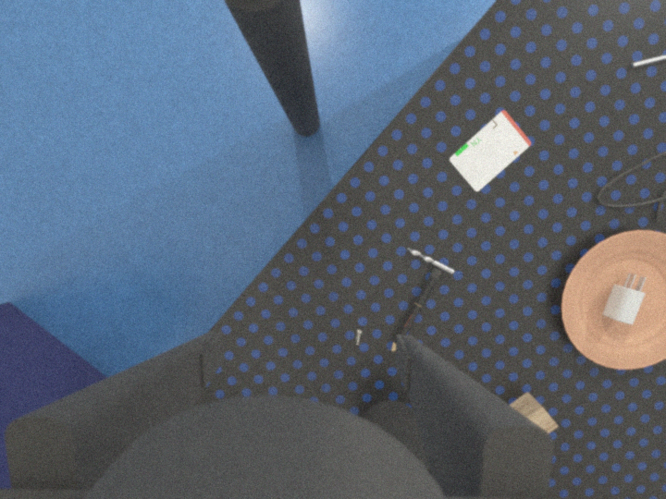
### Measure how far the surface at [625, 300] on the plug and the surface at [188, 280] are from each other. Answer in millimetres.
A string stretched from the surface at [625, 300] on the plug to the surface at [188, 280] would measure 1150 millimetres.

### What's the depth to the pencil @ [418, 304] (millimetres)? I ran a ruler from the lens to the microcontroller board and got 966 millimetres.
The range from the camera to the pencil @ [418, 304] is 439 millimetres.

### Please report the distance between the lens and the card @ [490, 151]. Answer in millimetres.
Measured from the camera, the card @ [490, 151] is 423 millimetres away.

